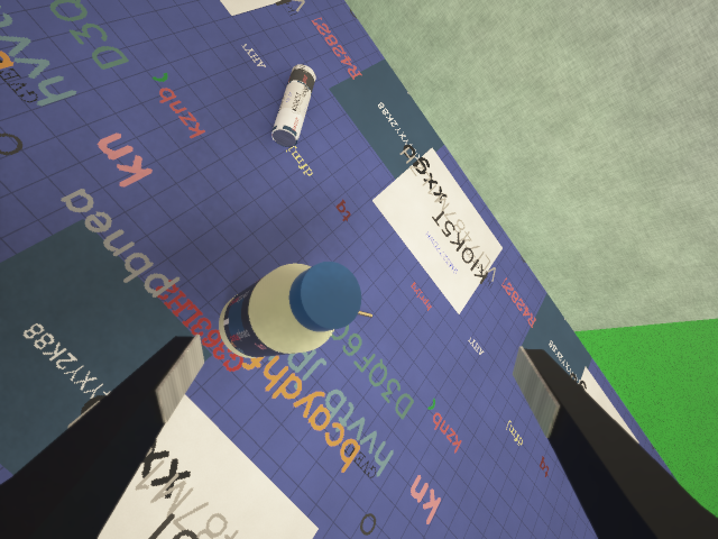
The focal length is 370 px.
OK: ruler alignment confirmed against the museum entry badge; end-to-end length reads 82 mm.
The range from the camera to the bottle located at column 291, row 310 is 166 mm.
